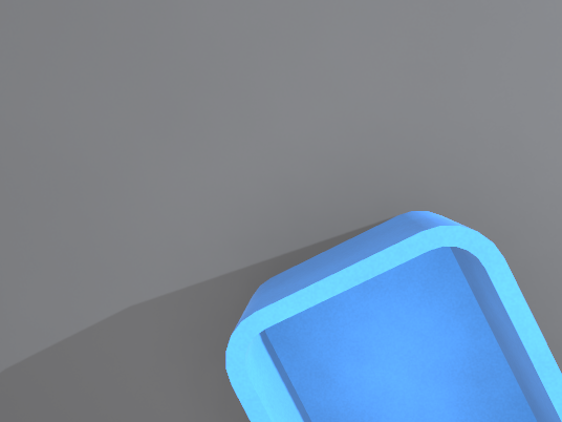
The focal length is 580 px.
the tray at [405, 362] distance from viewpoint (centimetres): 18.2
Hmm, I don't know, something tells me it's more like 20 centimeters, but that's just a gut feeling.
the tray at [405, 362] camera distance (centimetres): 18.2
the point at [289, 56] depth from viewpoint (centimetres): 18
